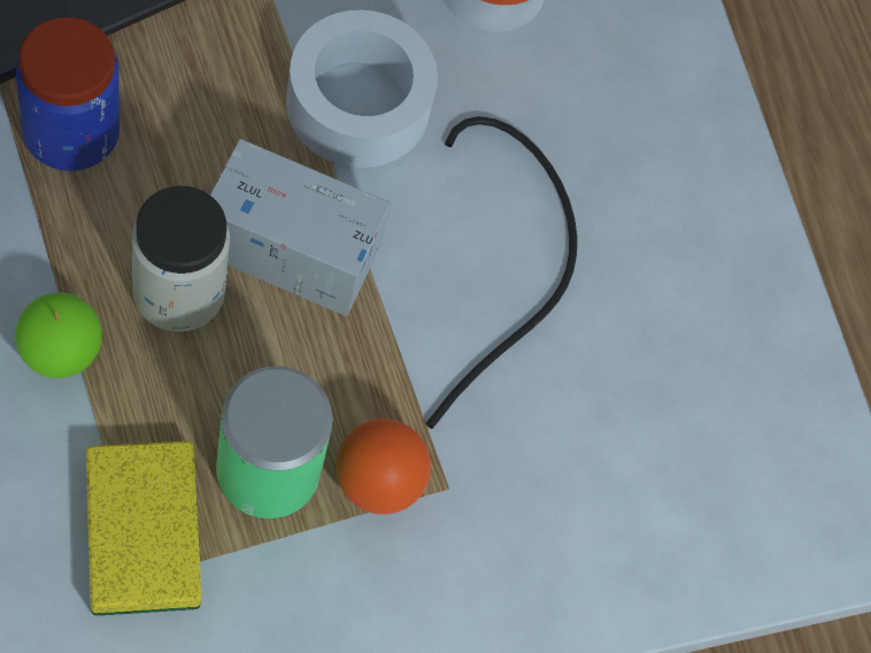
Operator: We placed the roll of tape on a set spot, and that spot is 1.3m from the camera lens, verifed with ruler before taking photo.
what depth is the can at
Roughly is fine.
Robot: 1.1m
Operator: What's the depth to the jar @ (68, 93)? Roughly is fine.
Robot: 1.2m
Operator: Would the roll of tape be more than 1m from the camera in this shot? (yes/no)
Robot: yes
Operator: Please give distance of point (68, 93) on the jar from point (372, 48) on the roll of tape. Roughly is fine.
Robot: 0.2m
